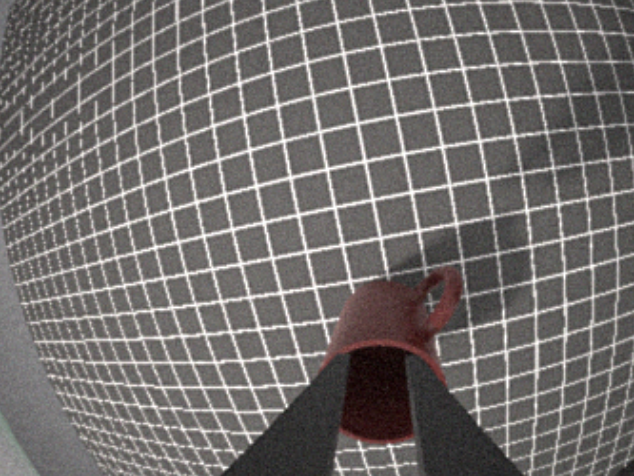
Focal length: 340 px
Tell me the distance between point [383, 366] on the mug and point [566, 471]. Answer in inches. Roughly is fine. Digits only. 11
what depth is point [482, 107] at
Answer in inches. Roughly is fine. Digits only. 8
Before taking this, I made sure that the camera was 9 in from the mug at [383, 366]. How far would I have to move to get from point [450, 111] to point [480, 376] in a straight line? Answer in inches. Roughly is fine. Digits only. 8
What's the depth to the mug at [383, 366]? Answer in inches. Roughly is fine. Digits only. 9
